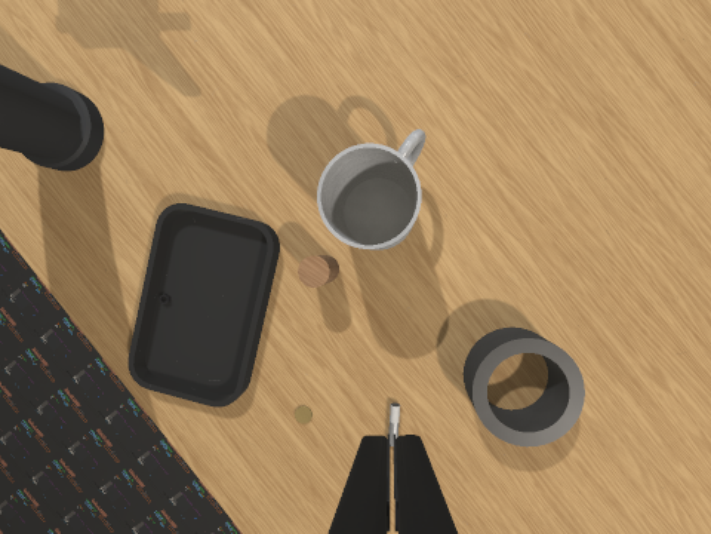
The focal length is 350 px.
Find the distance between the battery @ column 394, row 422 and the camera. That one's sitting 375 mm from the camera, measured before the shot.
You said it's 375 mm.
